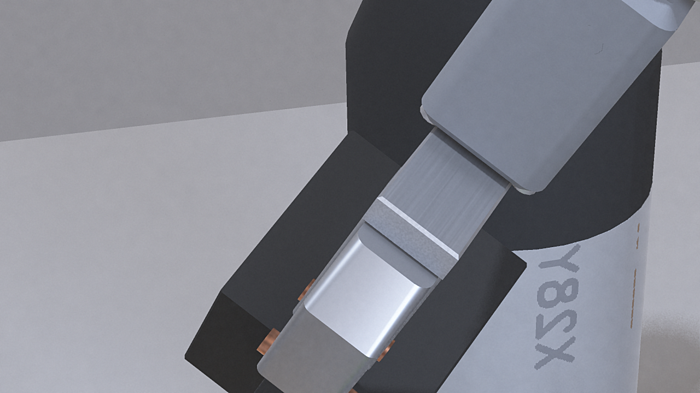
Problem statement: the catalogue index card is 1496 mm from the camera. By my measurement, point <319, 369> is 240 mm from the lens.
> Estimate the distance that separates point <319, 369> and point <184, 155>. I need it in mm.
433 millimeters
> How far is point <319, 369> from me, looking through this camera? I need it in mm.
240 millimeters
